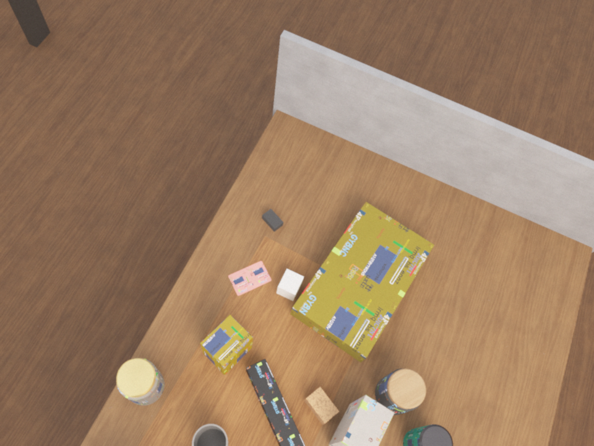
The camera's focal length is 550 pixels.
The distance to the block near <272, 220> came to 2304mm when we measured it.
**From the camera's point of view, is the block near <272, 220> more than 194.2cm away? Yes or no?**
Yes

